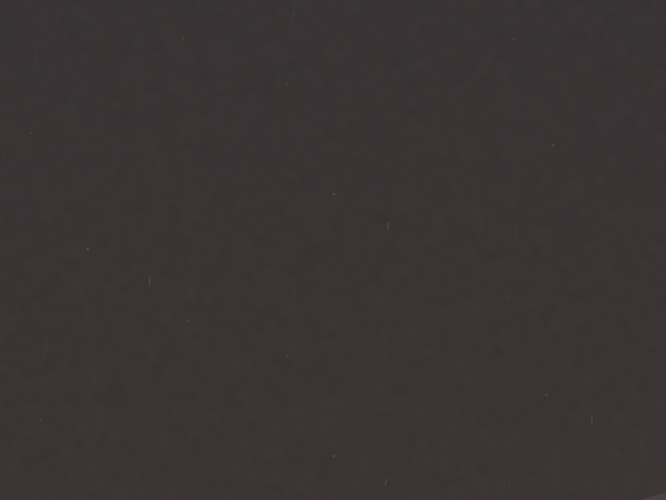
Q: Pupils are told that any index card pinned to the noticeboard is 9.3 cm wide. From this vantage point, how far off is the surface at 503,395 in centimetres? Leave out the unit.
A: 96.3
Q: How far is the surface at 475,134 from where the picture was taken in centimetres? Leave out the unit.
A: 92.3
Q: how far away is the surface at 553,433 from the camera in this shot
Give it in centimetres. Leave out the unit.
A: 98.3
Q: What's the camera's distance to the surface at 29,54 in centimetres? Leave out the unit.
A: 81.1
